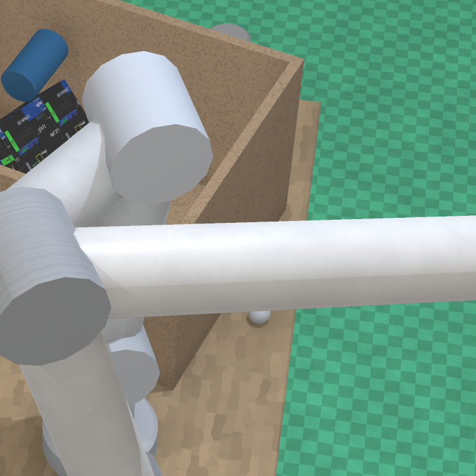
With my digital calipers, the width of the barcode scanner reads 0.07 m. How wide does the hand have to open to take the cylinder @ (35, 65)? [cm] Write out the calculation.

Distance from the camera ~ 189.2 cm
Edges: (19, 53), (50, 77)
Size in pixels = sqrt((50 - 19)**2 + (77 - 53)**2) = 39 px
Focal length ~ 1740 px
Real size = distance from the camera * size in pixels / focal length = 189.2 * 39 / 1740 = 4.2 cm
